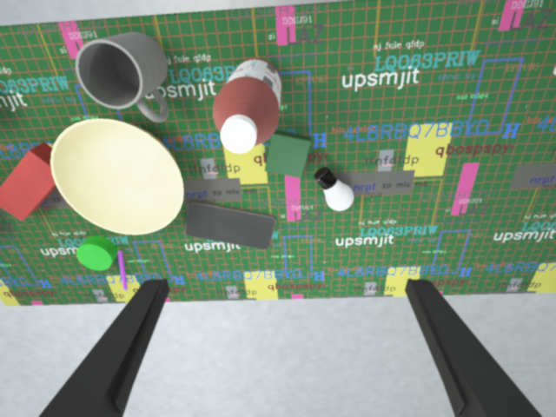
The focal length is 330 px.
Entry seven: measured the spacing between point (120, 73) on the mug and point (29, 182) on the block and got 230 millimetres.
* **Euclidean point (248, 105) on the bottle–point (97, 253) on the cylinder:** 453 millimetres
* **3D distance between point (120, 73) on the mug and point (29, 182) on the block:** 230 millimetres
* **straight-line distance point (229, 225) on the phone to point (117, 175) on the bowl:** 198 millimetres
